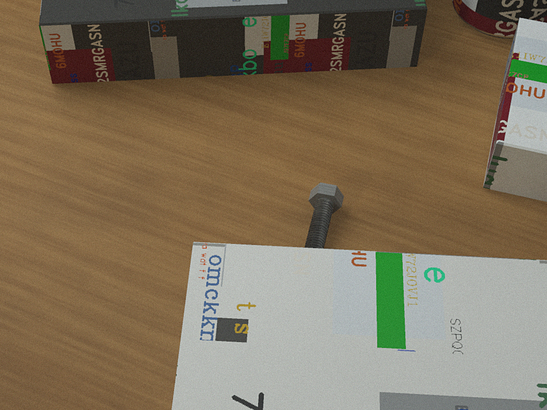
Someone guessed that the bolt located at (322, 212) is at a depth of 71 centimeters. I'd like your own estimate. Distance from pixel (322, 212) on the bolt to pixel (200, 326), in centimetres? About 8 centimeters.
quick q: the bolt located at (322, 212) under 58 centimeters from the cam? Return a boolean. True
